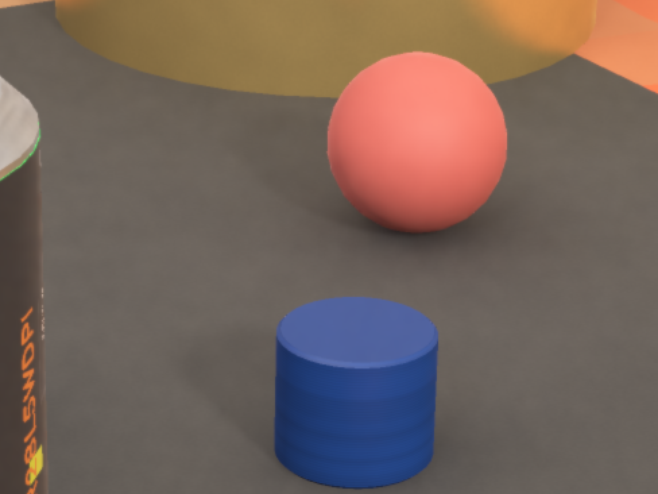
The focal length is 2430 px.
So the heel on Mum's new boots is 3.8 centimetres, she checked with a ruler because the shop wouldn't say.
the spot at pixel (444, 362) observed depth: 51.7 centimetres.
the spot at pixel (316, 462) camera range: 46.4 centimetres.
